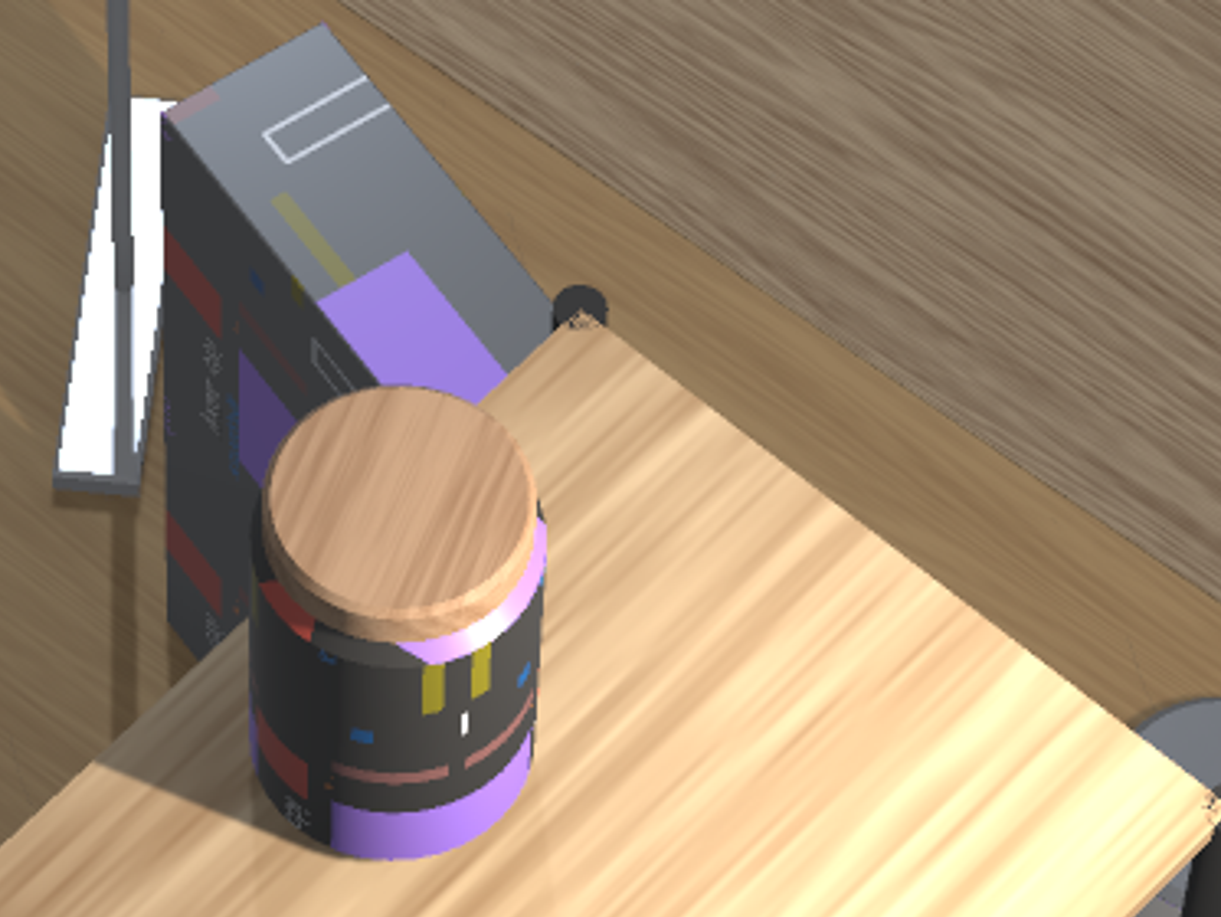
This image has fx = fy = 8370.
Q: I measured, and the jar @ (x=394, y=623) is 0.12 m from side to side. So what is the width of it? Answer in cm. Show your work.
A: Actual size ≈ 12.0 cm (from the question)
There's nothing to calculate: the width is 12.0 cm.
